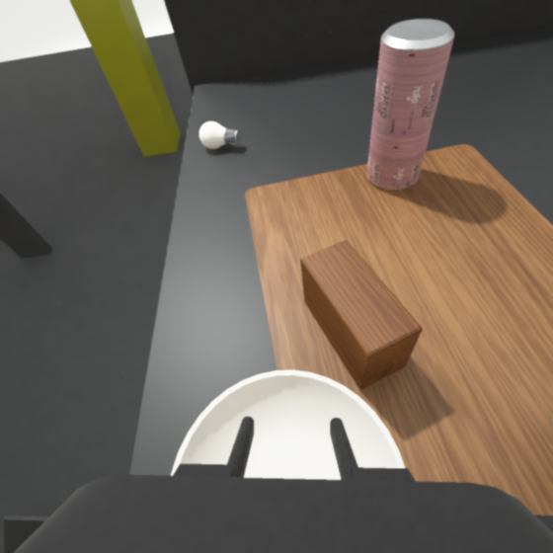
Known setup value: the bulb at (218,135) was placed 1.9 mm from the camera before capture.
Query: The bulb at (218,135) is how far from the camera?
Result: About 419 mm, going by the photo. Is 1.9 mm a typo?
